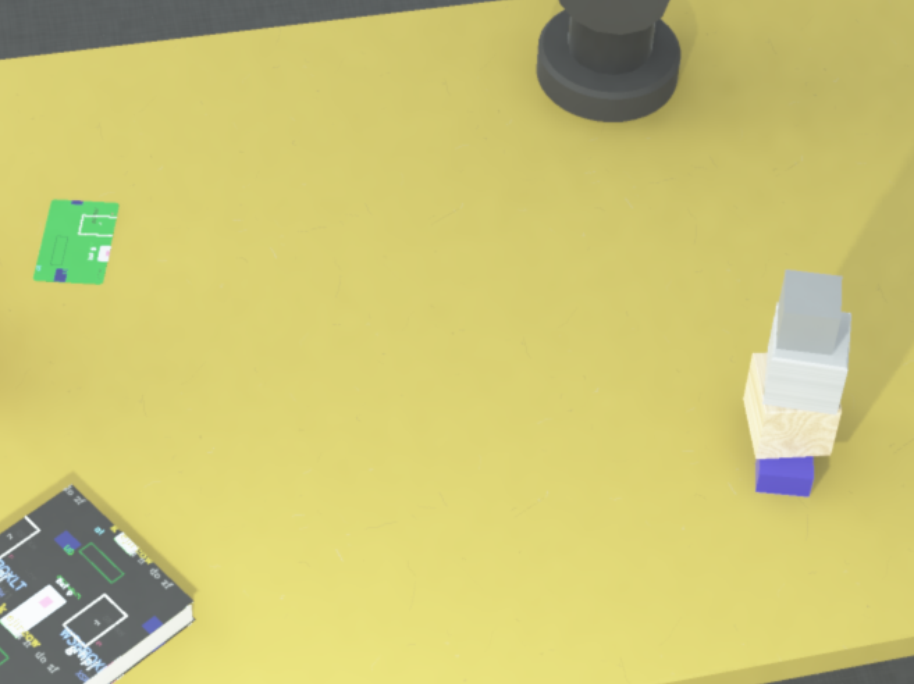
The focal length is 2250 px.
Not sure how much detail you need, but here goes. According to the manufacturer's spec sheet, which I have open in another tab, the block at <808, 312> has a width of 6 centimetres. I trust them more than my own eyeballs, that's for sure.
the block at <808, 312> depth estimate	211 centimetres.
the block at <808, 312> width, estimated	6 centimetres.
